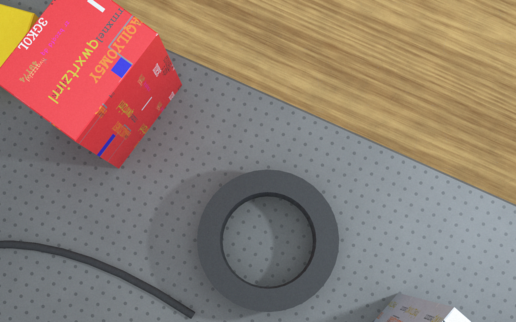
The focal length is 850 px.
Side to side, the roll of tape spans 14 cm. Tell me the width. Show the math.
Physical size = 14.0 cm, as given
No estimate is needed, so the answer is 14.0 cm.
